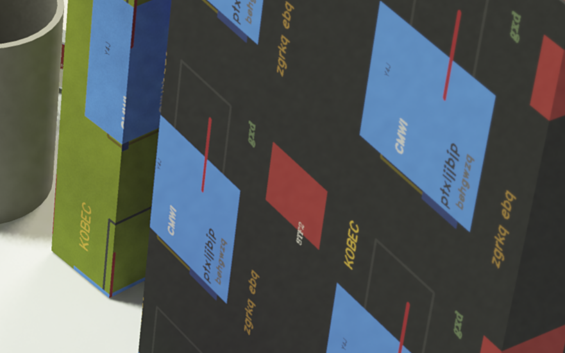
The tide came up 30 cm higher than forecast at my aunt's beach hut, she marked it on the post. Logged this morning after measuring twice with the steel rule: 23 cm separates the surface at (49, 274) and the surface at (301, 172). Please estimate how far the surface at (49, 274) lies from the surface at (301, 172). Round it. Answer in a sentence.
I get 23 cm.
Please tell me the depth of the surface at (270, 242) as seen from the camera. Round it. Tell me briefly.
98 cm.
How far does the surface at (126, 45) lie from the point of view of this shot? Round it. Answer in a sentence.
That's 106 cm.
